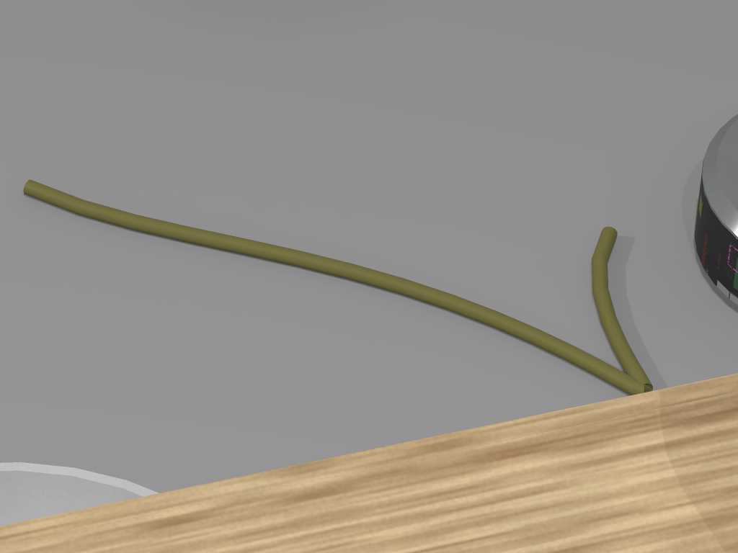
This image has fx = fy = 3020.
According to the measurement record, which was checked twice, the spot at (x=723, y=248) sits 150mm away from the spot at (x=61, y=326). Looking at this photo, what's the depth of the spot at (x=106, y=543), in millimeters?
The camera is 348mm from the spot at (x=106, y=543).
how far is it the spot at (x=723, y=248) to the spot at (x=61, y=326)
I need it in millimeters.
It's 150mm, as stated.
